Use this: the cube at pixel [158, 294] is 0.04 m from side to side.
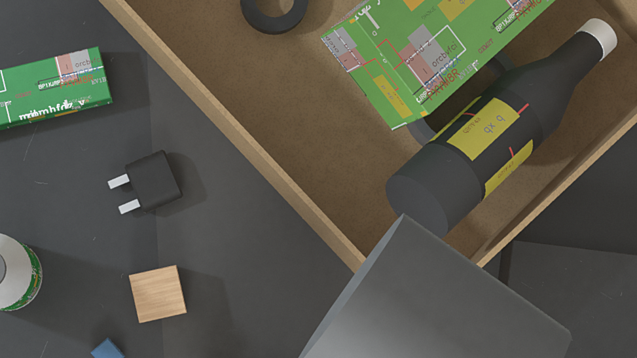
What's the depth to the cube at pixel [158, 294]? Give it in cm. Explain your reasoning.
Real size = 4.0 cm (given)
Edges: (134, 299), (181, 288)
Size in the image = sqrt((181 - 134)^2 + (299 - 288)^2) = 48 px
Focal length ≈ 1990 px
Distance from the camera = focal length * real size / size in the image = 1990 * 4.0 / 48 = 165.8 cm
